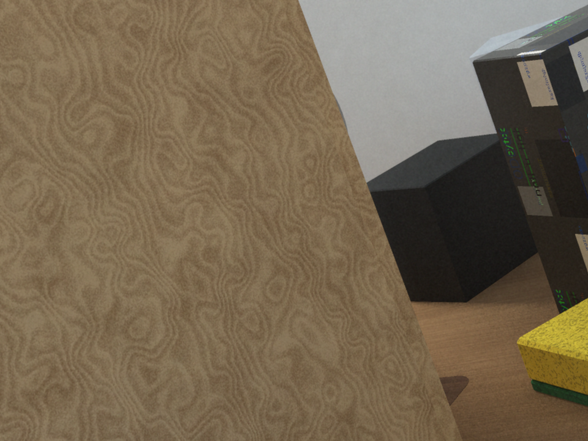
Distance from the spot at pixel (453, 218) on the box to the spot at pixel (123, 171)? Around 40.3 cm.
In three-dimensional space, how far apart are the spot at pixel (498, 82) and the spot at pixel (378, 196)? Around 16.4 cm.
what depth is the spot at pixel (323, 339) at Around 52.9 cm.
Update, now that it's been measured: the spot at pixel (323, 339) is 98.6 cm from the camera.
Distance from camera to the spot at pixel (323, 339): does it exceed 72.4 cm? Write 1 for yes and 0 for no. 1
